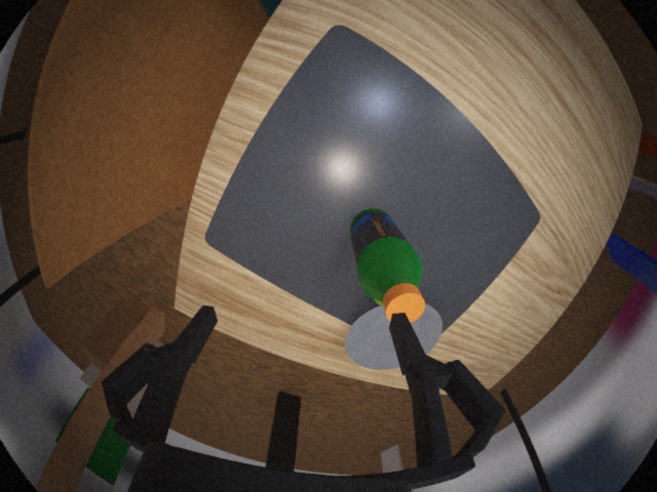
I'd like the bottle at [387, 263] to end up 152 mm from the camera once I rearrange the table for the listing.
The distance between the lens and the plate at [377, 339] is 395 mm.
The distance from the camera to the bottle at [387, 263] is 186 mm.
